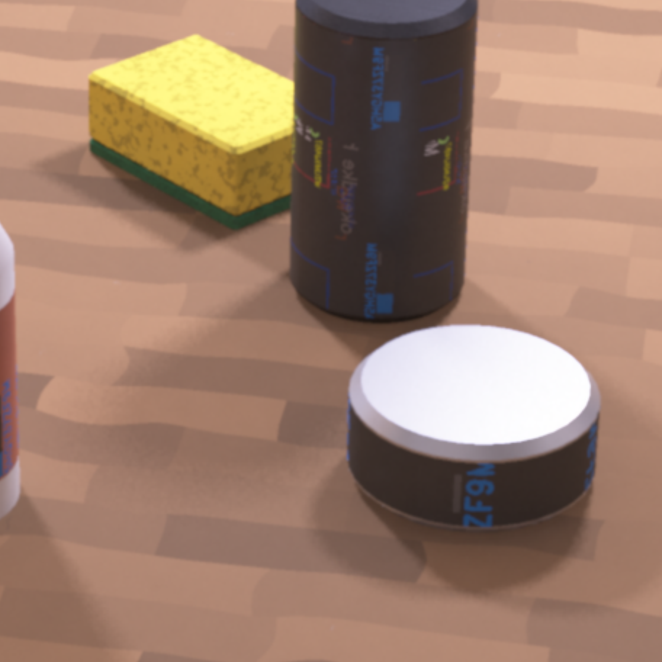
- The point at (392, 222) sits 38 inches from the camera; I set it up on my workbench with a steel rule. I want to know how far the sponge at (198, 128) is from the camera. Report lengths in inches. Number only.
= 40.6
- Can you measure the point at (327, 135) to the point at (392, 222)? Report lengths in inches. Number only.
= 1.3
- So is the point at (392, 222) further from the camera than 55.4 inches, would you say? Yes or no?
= No
